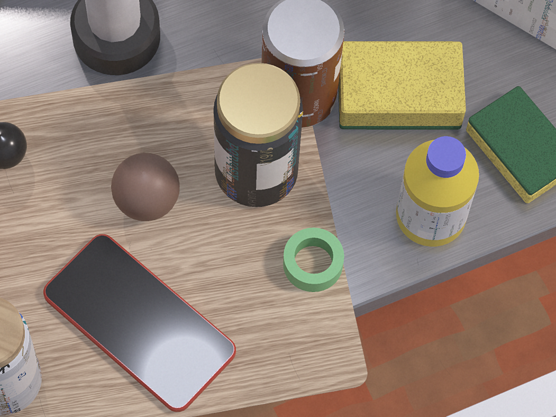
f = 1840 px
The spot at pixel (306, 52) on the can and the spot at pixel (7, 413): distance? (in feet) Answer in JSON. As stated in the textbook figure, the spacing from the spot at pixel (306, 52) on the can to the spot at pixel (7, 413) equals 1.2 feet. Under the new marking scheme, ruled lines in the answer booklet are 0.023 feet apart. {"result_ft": 1.2}
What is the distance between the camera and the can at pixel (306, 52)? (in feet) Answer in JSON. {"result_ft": 4.7}
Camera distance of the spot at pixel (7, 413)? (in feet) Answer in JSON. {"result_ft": 4.7}
